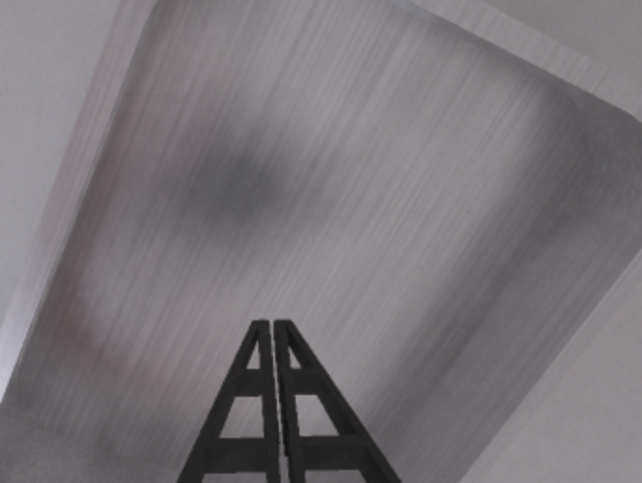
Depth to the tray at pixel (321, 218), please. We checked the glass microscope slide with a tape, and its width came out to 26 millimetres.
approximately 171 millimetres
